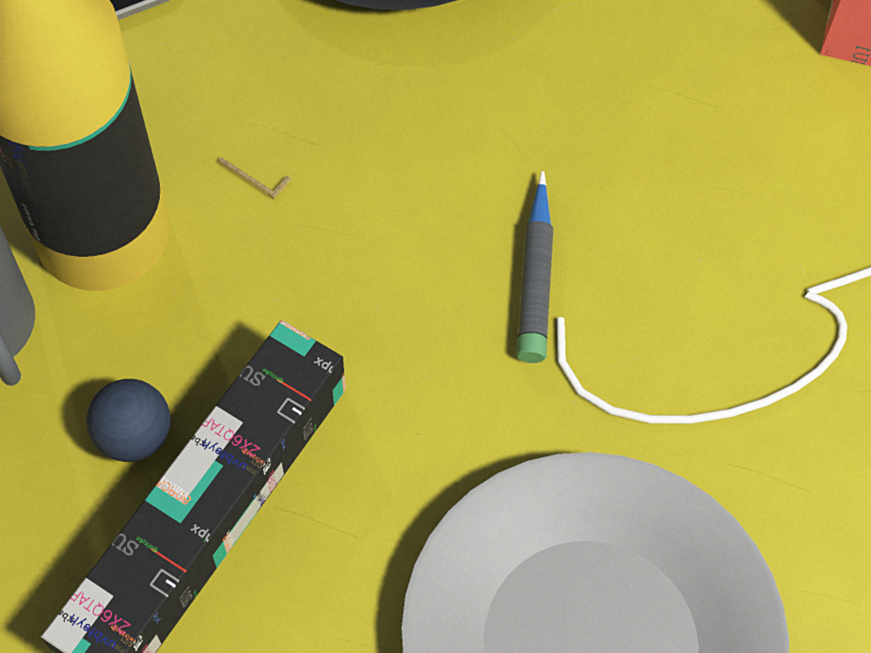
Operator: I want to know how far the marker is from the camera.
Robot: 0.898 m
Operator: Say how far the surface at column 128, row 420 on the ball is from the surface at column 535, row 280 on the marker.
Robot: 0.23 m
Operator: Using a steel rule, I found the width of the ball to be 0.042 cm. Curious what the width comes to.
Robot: 0.042 cm can't be right. It looks like about 0.042 m.
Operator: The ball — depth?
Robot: 0.836 m
